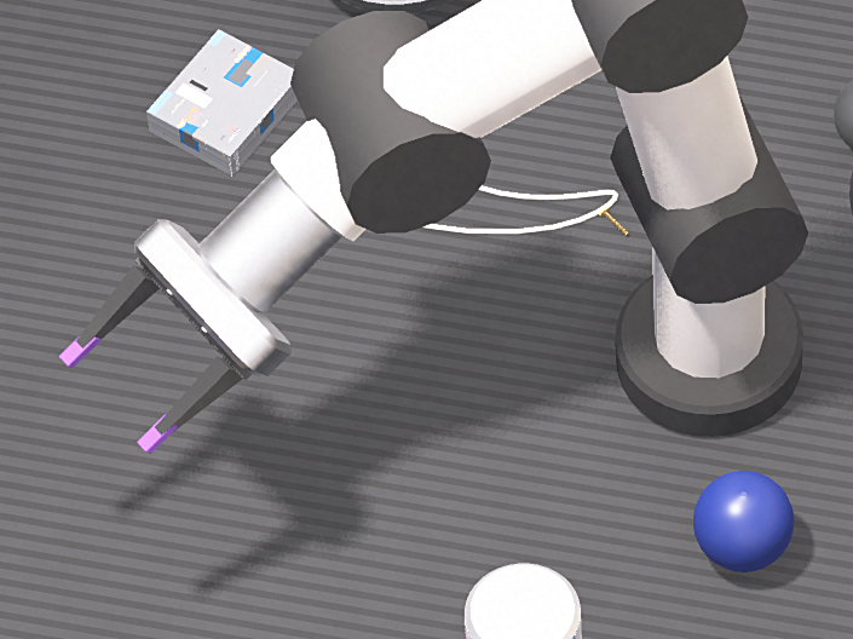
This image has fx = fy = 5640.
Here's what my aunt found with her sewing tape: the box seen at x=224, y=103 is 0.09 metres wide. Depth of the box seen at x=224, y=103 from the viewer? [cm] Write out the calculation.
True size ≈ 9.0 cm, as given
Edge pixels: (184, 150), (266, 54)
Size in pixels = sqrt((266 - 184)^2 + (150 - 54)^2) = 126 px
Depth = focal length * true size / size in pixels = 5640 * 9.0 / 126 = 402.9 cm
